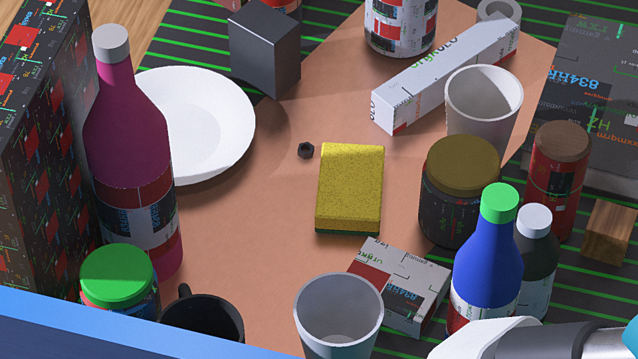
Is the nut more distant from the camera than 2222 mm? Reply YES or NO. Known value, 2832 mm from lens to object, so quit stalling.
YES
